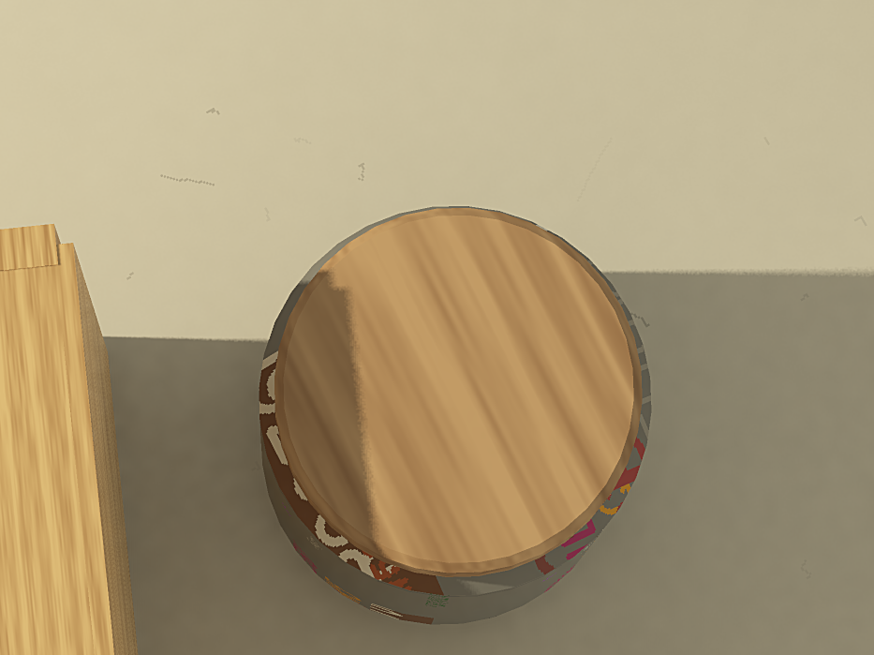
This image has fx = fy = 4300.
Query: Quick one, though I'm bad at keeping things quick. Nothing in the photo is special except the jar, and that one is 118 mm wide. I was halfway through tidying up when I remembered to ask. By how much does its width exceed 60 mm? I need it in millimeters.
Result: 58 mm
